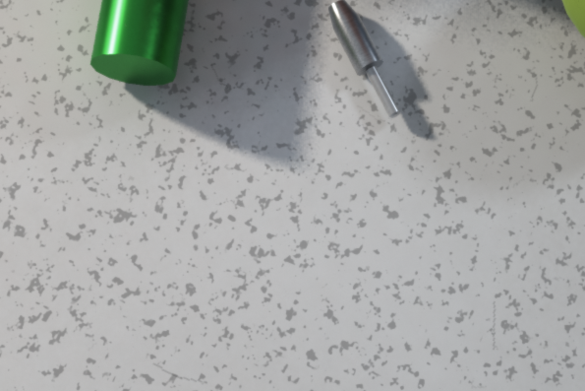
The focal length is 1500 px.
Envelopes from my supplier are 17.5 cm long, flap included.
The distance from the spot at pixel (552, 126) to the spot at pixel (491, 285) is 5.7 cm.
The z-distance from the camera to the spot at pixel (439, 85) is 48.6 cm.
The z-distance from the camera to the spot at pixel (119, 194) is 47.2 cm.
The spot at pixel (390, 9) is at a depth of 49.2 cm.
